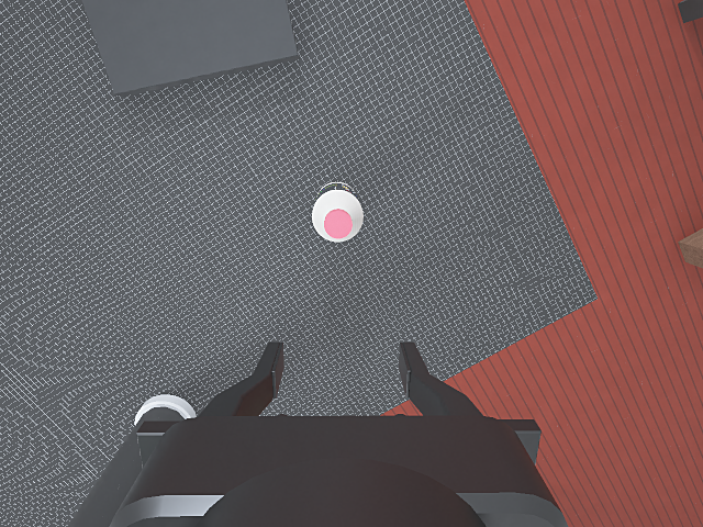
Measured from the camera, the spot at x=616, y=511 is 179.3 centimeters away.
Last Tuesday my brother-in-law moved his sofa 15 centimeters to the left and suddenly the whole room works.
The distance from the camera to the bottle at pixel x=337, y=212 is 43.1 centimeters.
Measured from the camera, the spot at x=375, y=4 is 50.8 centimeters away.
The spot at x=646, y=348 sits 156.3 centimeters from the camera.
